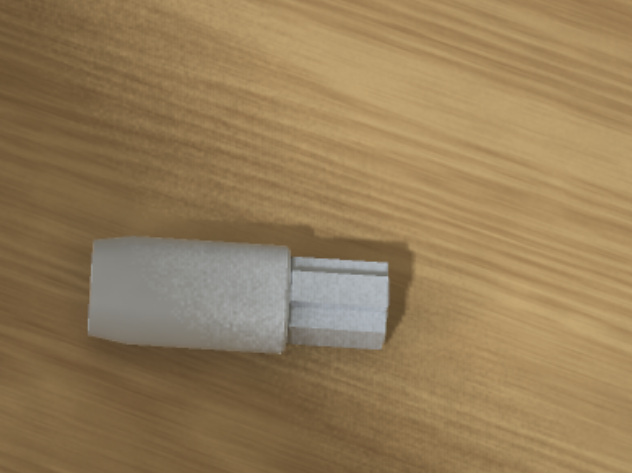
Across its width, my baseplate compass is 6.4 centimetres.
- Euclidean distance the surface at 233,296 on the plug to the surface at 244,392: 1.6 centimetres
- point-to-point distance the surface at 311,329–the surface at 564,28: 7.1 centimetres
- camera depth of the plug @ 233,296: 69.6 centimetres
